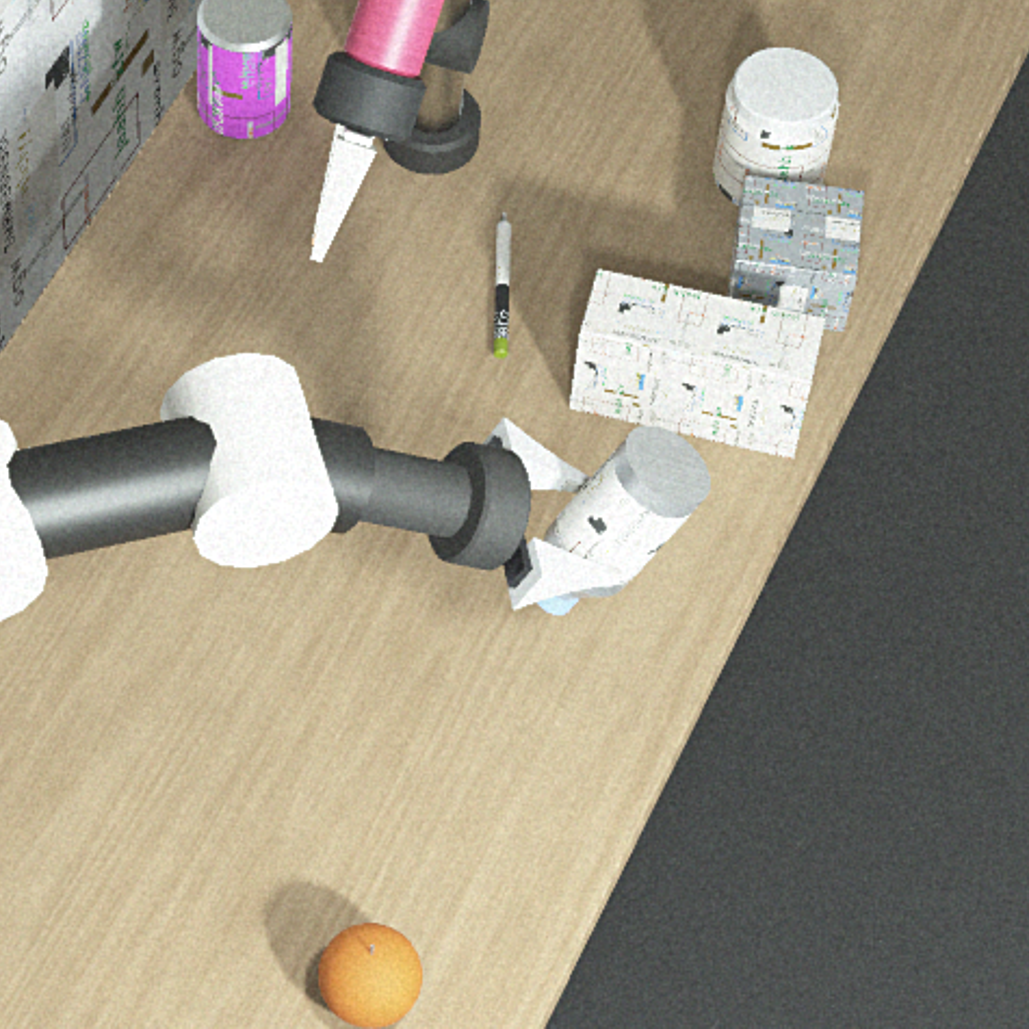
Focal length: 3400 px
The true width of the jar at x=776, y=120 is 0.08 m.
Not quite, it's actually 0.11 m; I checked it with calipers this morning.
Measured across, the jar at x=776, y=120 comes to 0.11 m.
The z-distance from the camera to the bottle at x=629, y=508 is 2.82 m.
